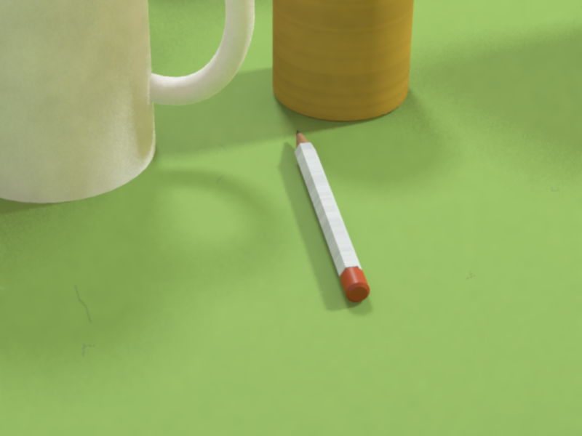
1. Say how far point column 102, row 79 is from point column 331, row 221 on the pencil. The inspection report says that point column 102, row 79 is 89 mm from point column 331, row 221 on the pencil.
89 mm.
